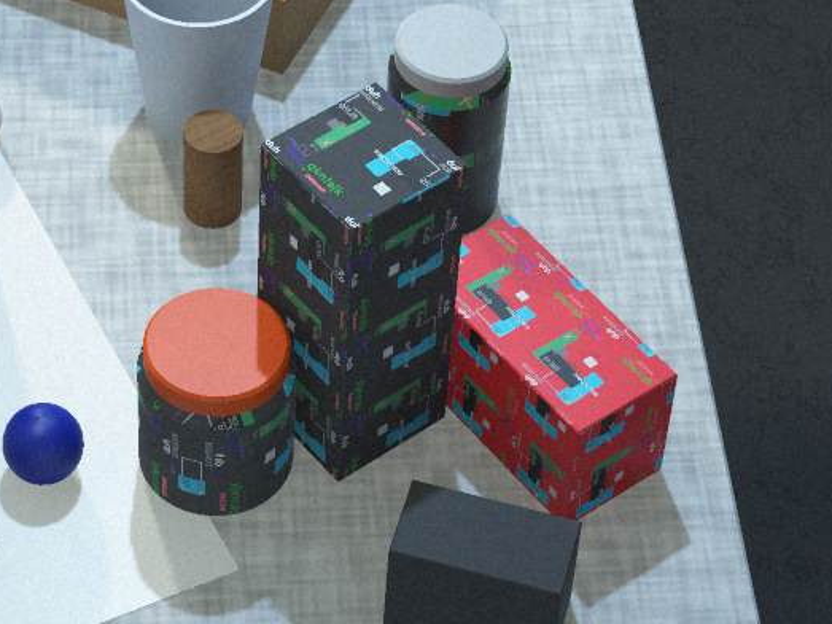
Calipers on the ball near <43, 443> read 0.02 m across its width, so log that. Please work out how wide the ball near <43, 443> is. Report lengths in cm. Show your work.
Real size = 2.0 cm (your figure)
So the width is 2.0 cm.
